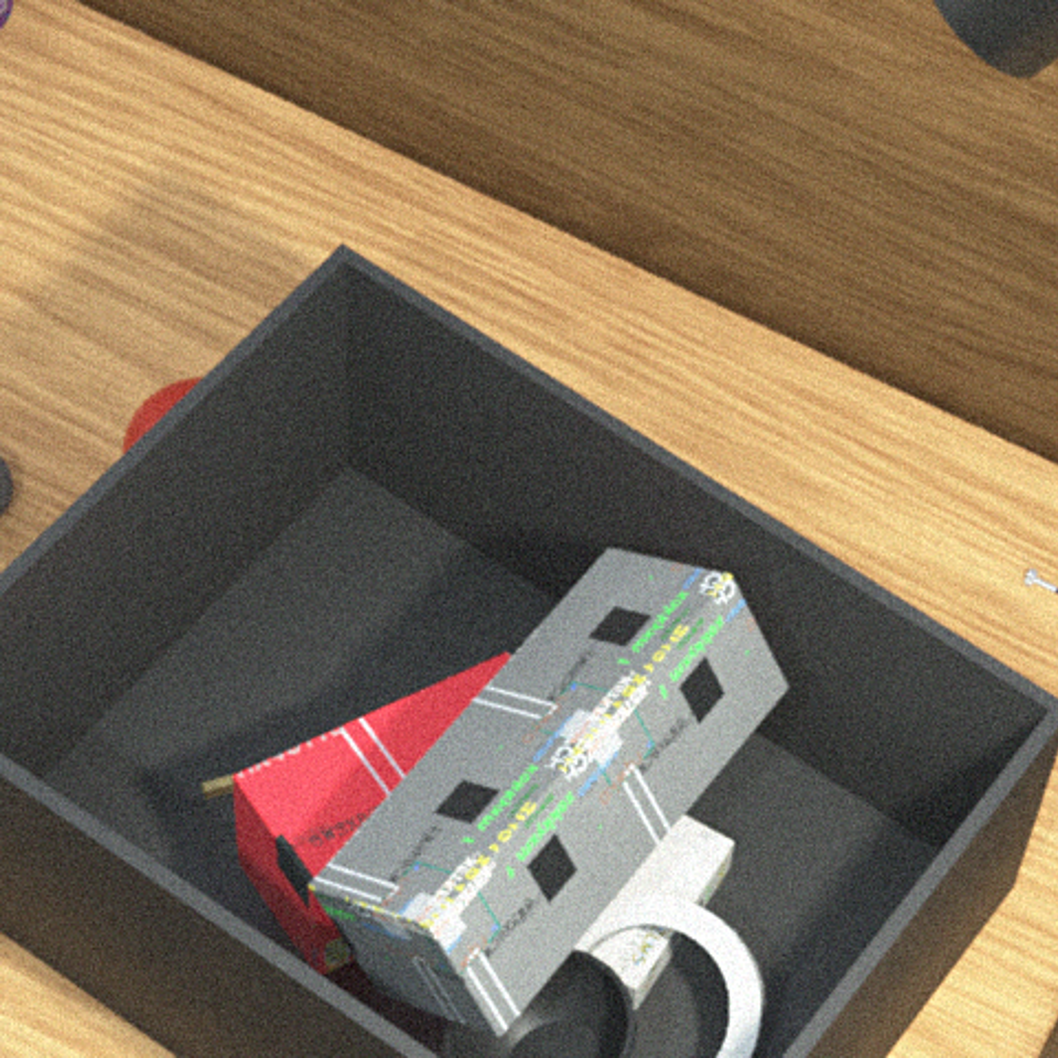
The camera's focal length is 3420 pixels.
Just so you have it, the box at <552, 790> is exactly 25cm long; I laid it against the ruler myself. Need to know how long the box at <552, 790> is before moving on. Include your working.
Real span: about 25.0 cm (as stated)
So the length is 25.0 cm.
